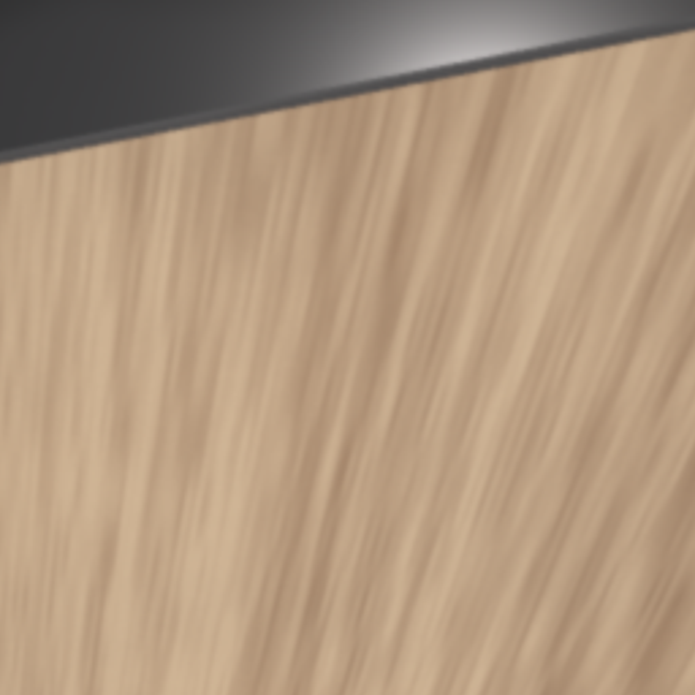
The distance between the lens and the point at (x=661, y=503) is 0.14 m.
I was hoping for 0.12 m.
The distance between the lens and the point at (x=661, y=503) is 0.14 m.
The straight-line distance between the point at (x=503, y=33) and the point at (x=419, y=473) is 0.05 m.
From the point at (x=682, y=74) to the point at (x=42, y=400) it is 0.07 m.
